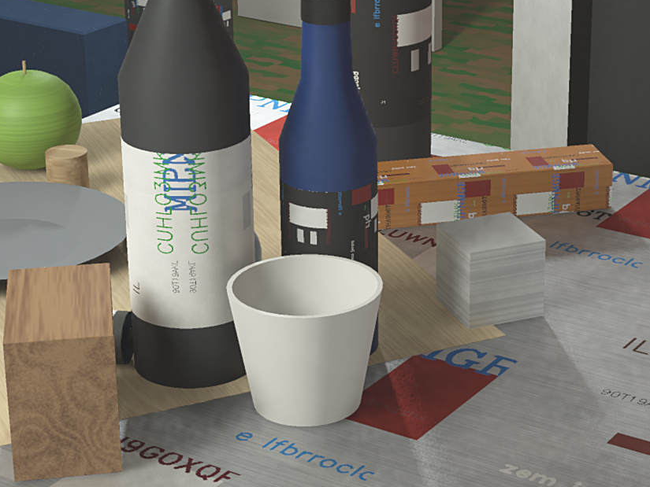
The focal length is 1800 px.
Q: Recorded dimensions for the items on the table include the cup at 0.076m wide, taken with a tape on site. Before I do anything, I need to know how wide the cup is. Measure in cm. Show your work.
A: Actual size = 7.6 cm (as stated)
Answer: 7.6 cm
